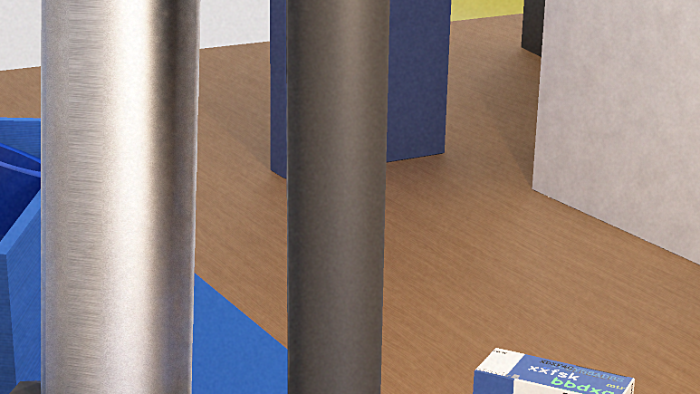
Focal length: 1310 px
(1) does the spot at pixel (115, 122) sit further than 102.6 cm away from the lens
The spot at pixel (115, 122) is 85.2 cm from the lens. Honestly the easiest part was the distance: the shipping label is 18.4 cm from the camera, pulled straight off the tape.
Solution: Nope.
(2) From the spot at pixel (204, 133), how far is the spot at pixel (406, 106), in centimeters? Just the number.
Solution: 103.3
